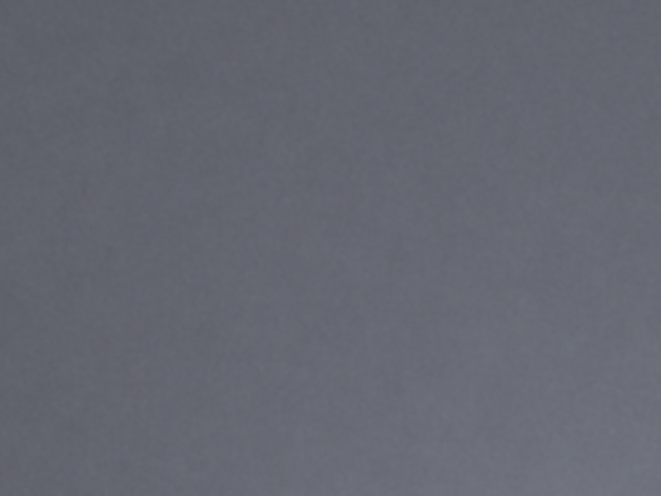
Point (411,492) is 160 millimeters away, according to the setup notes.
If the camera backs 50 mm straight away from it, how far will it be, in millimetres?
210 mm

